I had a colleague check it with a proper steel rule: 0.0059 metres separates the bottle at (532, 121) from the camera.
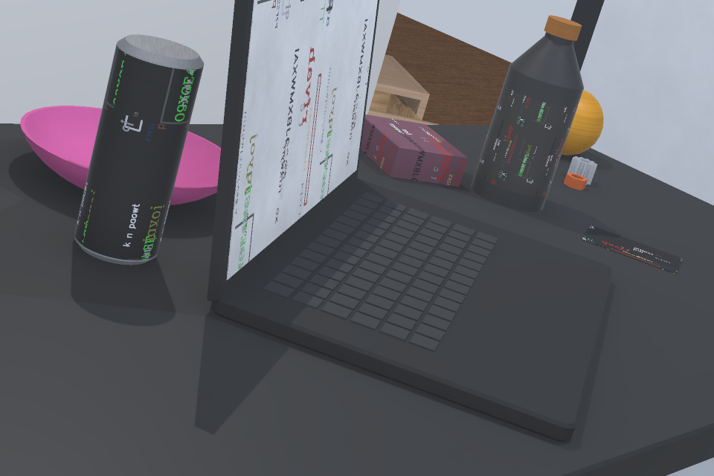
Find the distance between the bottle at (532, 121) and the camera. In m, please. About 1.16 metres, going by the photo. Is 0.0059 metres a typo?
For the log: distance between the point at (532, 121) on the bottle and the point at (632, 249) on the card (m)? 0.142 metres
